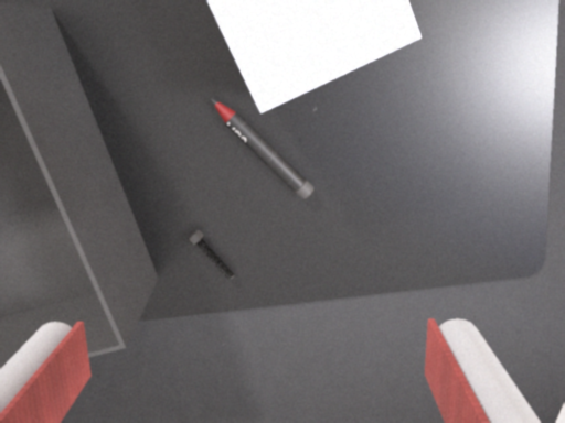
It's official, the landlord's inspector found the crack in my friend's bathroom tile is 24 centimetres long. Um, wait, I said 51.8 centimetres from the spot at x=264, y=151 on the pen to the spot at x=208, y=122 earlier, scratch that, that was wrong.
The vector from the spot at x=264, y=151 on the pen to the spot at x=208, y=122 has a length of 4.1 centimetres.
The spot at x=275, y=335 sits 38.7 centimetres from the camera.
